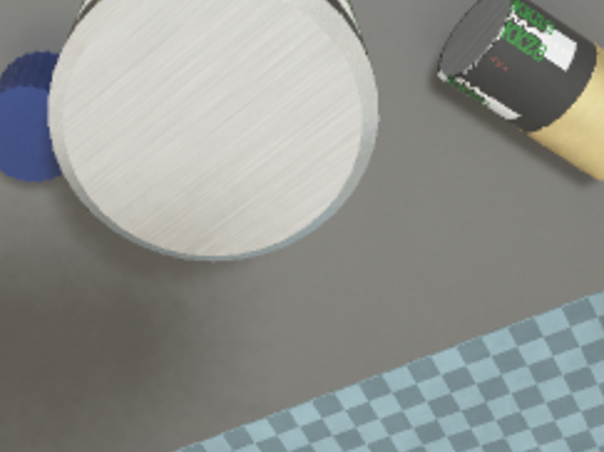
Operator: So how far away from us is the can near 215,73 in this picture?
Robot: 213 mm.
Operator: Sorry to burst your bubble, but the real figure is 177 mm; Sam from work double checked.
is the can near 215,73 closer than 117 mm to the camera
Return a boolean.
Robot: False
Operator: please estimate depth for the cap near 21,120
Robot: 250 mm.
